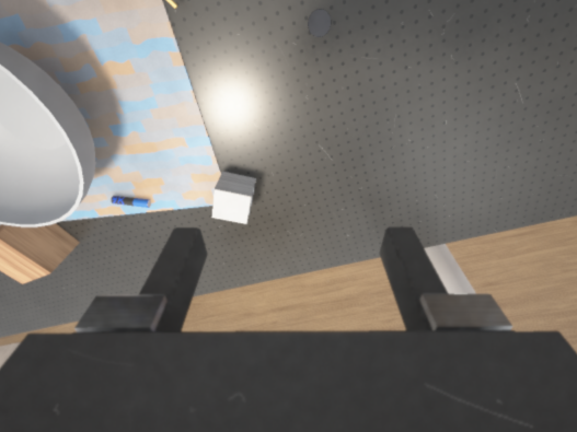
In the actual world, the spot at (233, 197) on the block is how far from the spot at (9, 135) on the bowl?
roughly 24.8 cm
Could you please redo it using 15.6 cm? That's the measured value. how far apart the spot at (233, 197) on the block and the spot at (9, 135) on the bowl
15.6 cm
